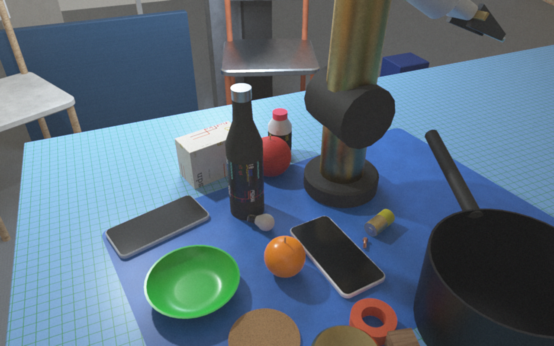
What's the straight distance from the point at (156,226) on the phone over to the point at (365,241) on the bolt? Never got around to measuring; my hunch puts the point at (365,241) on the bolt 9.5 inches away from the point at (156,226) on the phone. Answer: 13.5 inches
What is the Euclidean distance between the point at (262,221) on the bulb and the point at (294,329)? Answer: 7.6 inches
